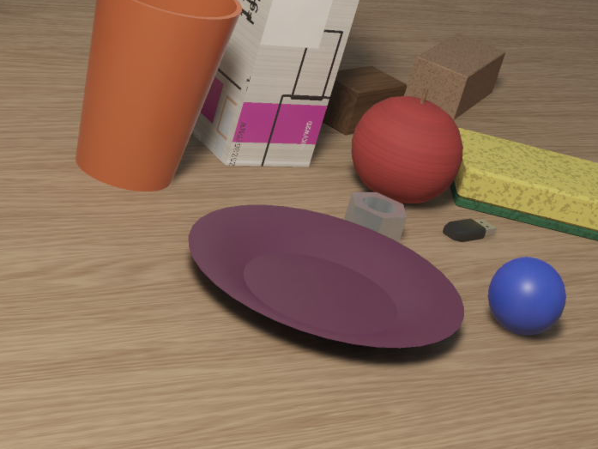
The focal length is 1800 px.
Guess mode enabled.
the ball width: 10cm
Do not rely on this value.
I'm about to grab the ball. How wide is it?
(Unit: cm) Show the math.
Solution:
Distance from the camera ≈ 98.0 cm
Endpoints: (488, 296), (565, 296)
Size in the image = 565 - 488 = 77 px
Real size = distance from the camera · size in the image / focal length = 98.0 · 77 / 1800 = 4.2 cm
